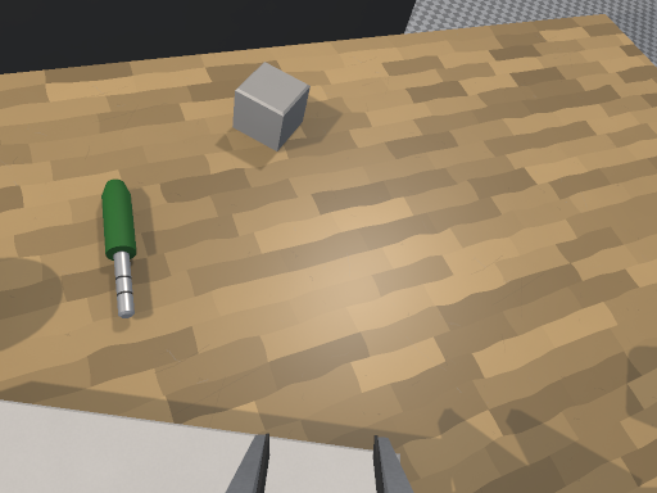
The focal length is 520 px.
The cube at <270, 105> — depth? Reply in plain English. The distance between the lens and the cube at <270, 105> is 10.4 in.
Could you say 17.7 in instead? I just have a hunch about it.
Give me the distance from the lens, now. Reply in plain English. Measured from the camera, the cube at <270, 105> is 10.4 in away.
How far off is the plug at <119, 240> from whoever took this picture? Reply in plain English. Along the camera's viewing axis, the plug at <119, 240> is 8.8 in out.
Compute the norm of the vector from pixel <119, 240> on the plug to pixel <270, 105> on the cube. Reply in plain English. In the real scene, pixel <119, 240> on the plug and pixel <270, 105> on the cube are separated by 3.9 in, point to point.
